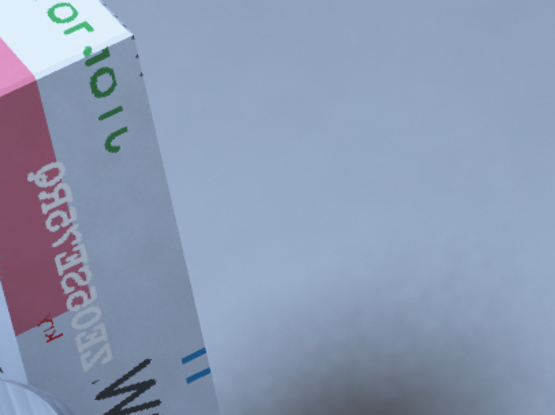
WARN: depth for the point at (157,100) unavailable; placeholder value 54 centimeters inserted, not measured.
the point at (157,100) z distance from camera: 96 centimeters
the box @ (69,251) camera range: 72 centimeters
